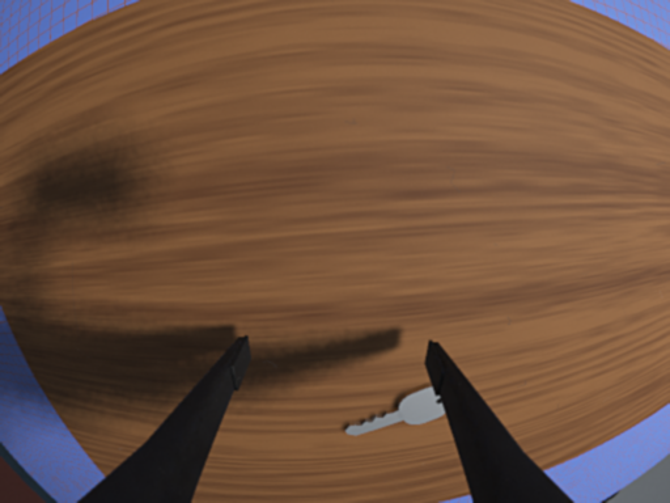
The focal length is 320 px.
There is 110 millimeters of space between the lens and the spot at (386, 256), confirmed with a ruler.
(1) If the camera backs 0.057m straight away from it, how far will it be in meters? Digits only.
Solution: 0.167
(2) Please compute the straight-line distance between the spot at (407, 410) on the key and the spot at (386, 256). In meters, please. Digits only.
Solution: 0.076
